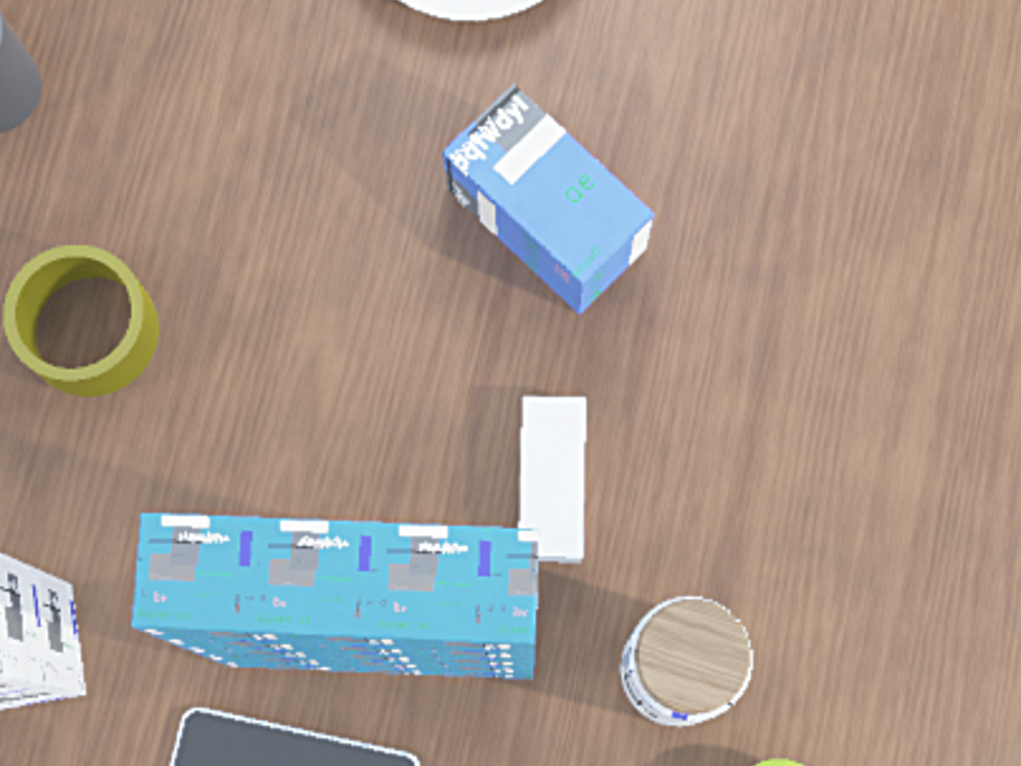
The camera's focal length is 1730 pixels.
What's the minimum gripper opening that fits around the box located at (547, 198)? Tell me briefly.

0.081 m, roughly.

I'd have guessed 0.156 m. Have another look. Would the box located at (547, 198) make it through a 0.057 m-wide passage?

no

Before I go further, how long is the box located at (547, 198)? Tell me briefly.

Approximately 0.134 m.

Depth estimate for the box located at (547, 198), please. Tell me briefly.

I'd estimate 1.115 m.

